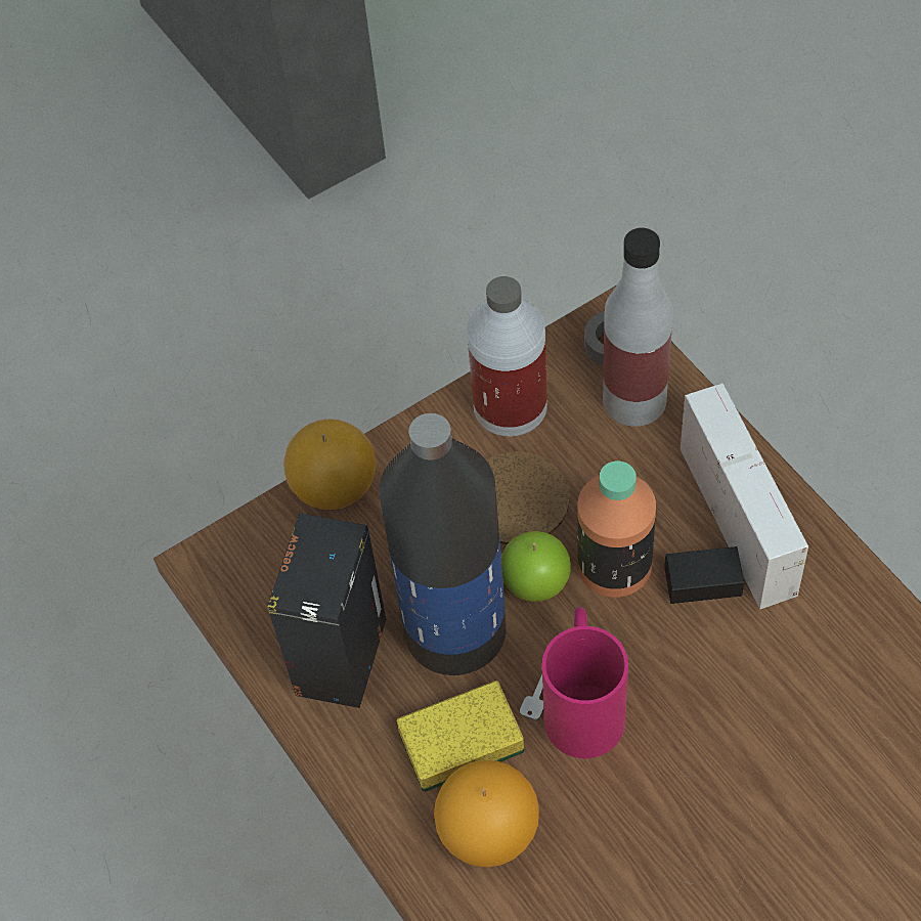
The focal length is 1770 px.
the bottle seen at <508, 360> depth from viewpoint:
5.1 ft
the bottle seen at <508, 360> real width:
0.2 ft
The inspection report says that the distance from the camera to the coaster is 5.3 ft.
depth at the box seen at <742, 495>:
5 ft
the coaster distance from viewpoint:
5.3 ft
